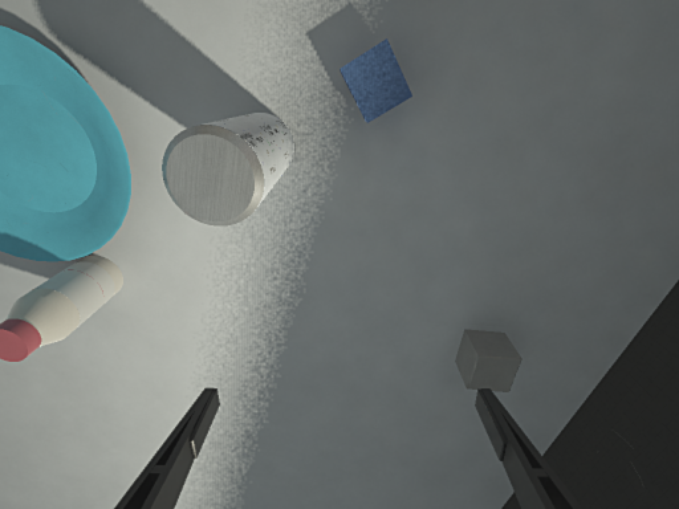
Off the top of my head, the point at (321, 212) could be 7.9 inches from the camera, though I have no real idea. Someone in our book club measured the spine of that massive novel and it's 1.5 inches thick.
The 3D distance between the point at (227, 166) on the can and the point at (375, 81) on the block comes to 5.3 inches.
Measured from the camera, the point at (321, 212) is 12.9 inches away.
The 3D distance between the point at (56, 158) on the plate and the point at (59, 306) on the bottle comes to 5.1 inches.
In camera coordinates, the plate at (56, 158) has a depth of 12.1 inches.
